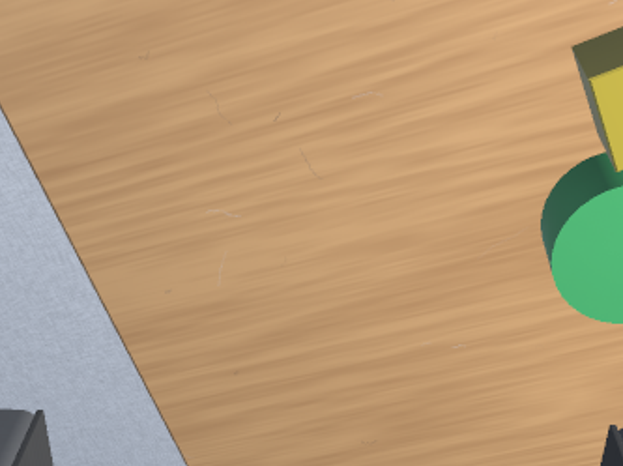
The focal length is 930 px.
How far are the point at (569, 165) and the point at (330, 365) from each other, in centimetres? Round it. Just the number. 12
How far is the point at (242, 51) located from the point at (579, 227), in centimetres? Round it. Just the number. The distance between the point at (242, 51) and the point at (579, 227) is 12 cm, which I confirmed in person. 12
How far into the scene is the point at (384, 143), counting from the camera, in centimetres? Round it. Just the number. 31
